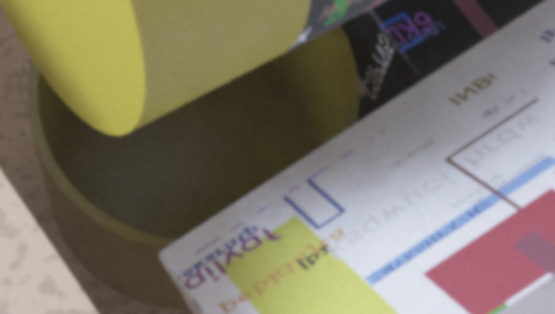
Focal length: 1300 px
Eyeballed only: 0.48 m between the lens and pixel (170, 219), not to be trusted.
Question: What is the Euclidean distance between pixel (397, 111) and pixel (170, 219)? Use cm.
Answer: 11.7

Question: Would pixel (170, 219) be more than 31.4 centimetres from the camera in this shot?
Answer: Yes

